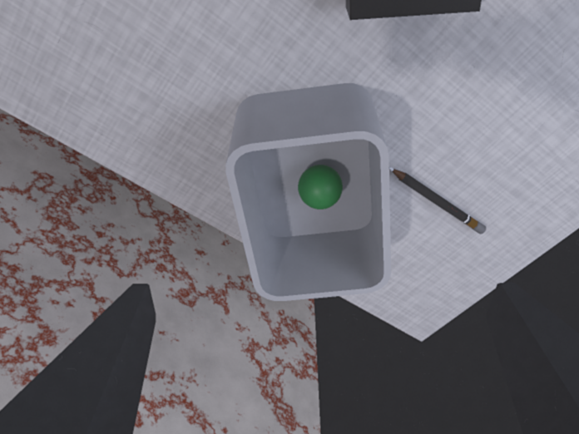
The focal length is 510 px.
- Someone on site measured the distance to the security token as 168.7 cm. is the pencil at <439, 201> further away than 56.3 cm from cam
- No.
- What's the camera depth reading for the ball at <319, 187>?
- 43.1 cm.
